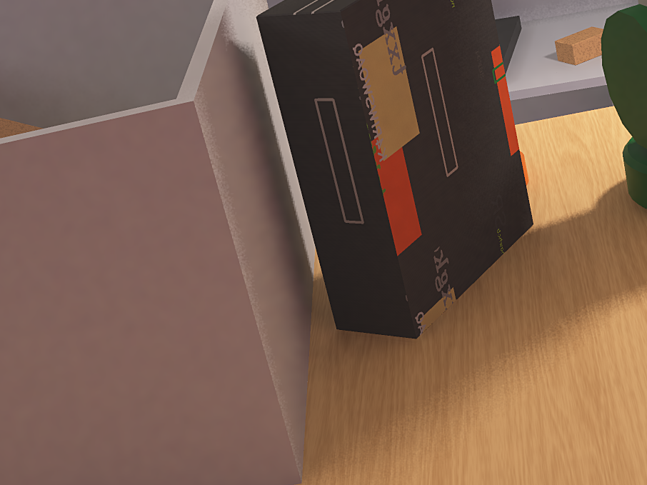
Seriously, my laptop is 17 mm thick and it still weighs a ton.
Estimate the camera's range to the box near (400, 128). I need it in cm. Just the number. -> 82.1
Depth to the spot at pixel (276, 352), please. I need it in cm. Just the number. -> 73.9
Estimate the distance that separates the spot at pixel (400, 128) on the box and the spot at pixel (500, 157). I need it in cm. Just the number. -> 12.4
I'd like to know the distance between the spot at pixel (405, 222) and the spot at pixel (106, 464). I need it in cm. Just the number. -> 23.5
